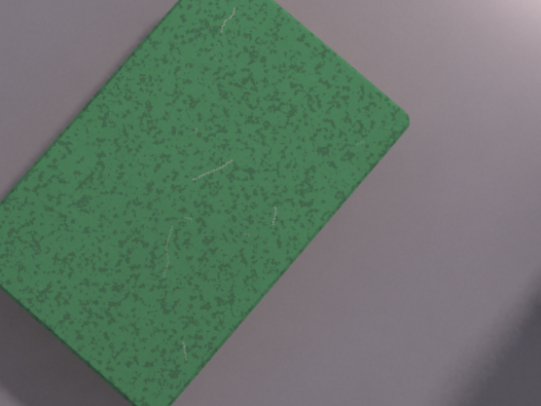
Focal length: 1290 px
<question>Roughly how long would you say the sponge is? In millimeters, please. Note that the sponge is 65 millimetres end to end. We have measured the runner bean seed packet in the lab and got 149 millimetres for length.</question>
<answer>The answer is 65 mm.</answer>
